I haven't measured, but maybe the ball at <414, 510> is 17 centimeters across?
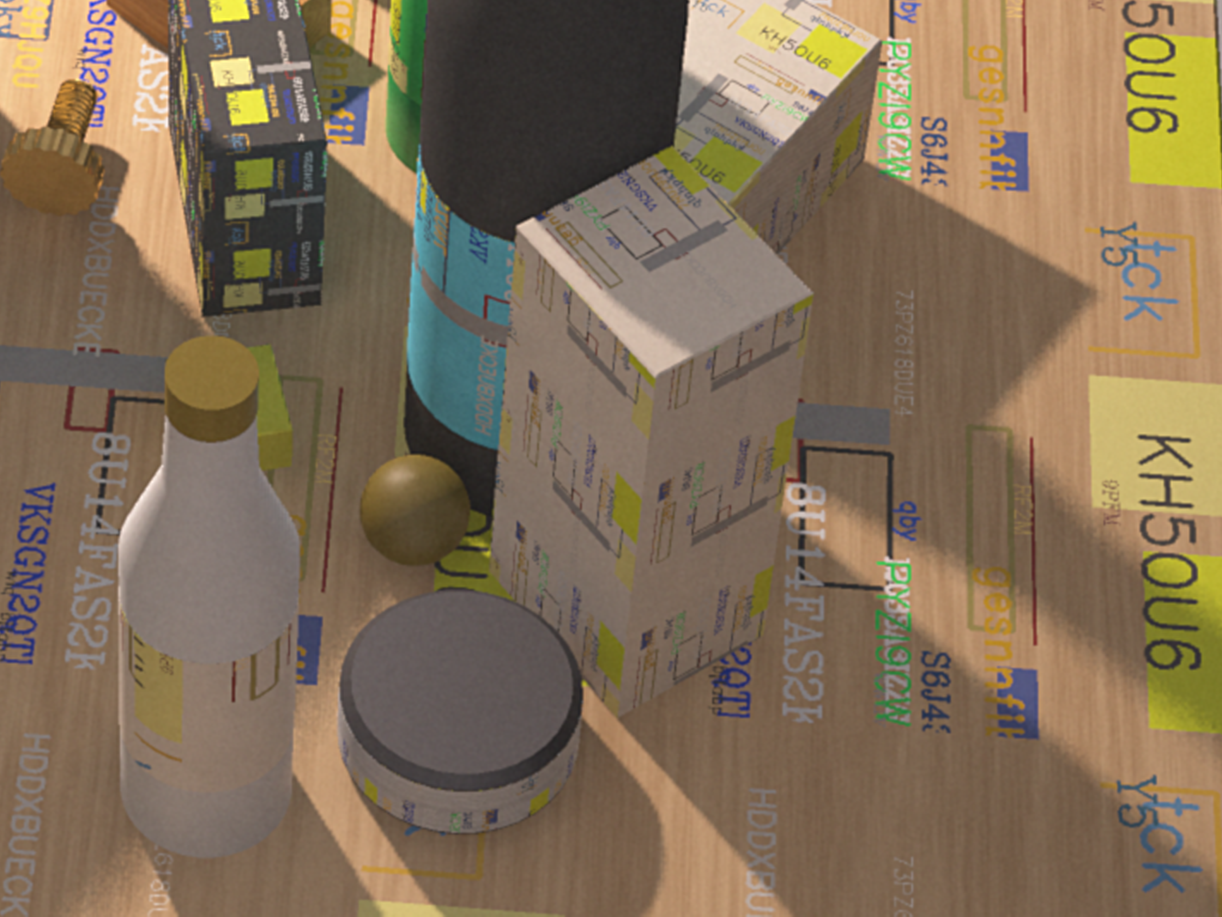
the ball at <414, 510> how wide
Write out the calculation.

Distance from the camera ≈ 192.2 cm
Edge pixels: (375, 472), (452, 548)
Apparent size = √((452 - 375)² + (548 - 472)²) = 108 px
Focal length ≈ 5380 px
Physical size = distance from the camera × apparent size / focal length = 192.2 × 108 / 5380 = 3.9 cm
